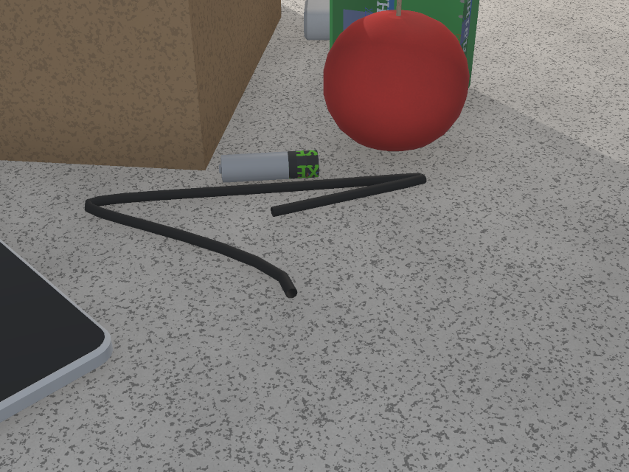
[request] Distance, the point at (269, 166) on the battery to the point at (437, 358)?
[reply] 0.149 m
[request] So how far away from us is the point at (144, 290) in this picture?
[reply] 0.323 m
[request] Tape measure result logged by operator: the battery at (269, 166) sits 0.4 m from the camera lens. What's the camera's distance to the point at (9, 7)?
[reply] 0.38 m
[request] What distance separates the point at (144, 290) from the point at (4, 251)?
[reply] 0.068 m
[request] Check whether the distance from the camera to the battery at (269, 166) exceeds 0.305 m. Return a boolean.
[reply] True
